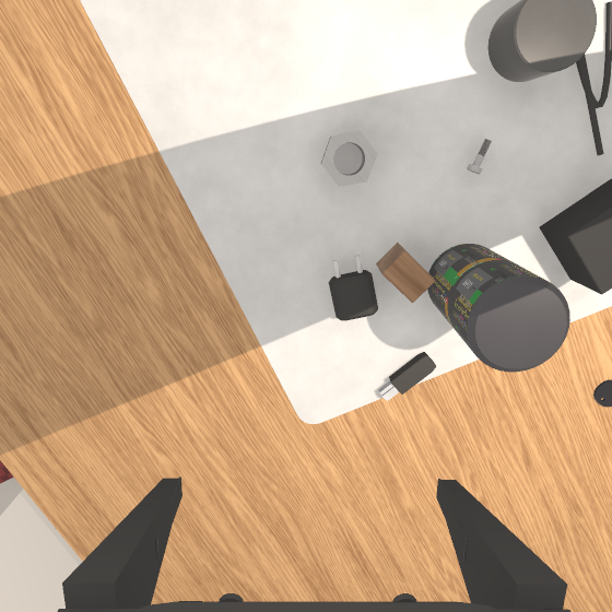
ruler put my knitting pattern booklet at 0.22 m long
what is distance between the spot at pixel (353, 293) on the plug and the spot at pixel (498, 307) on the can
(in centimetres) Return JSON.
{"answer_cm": 13.2}
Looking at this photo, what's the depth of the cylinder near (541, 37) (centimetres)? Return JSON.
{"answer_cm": 32.7}
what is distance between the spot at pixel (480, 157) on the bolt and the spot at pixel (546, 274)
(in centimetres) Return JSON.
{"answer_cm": 12.1}
